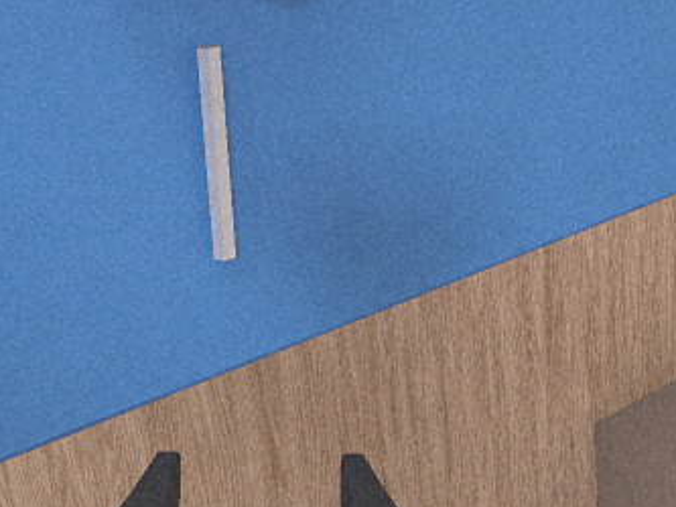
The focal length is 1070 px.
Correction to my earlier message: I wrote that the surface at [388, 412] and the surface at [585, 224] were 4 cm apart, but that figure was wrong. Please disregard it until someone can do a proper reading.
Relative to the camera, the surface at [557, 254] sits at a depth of 141 cm.
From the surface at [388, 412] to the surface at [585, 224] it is 106 cm.
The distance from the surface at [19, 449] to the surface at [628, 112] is 16 cm.
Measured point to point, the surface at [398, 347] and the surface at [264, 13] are 111 cm apart.
